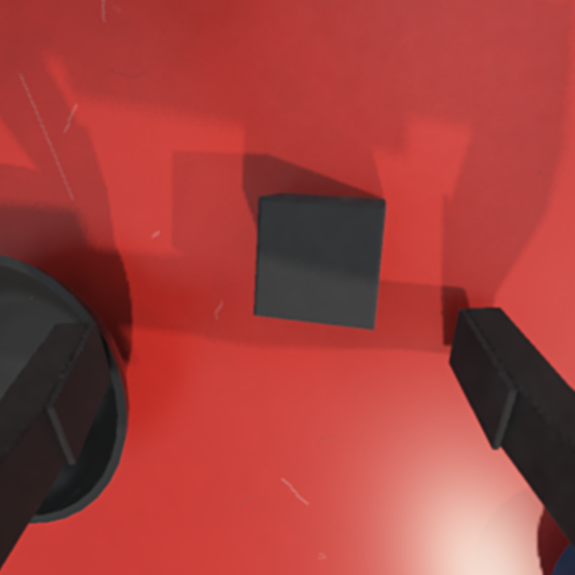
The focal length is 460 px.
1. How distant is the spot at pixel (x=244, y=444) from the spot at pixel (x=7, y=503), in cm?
8 centimeters
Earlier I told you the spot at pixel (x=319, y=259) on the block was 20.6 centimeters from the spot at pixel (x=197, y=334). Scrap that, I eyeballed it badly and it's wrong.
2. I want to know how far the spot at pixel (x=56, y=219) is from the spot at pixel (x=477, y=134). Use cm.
13.3 centimeters
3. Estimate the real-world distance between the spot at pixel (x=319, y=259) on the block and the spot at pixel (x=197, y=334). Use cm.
6.1 centimeters
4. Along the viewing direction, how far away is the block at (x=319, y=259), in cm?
10.6 centimeters
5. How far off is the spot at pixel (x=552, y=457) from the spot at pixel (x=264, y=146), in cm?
10.2 centimeters
